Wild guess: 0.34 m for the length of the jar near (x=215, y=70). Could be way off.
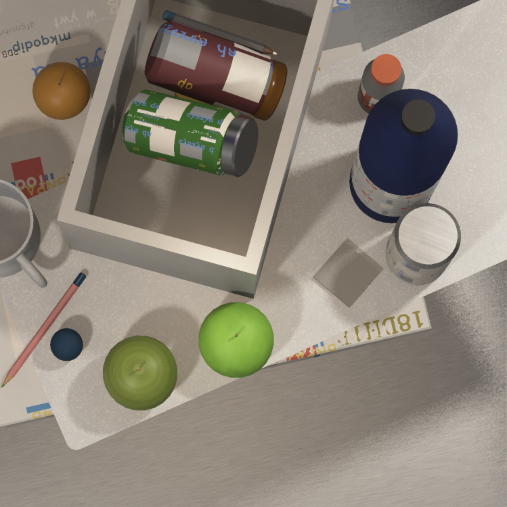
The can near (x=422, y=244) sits 2.05 m from the camera.
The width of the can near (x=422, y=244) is 0.06 m.
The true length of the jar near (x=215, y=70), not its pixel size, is 0.14 m.
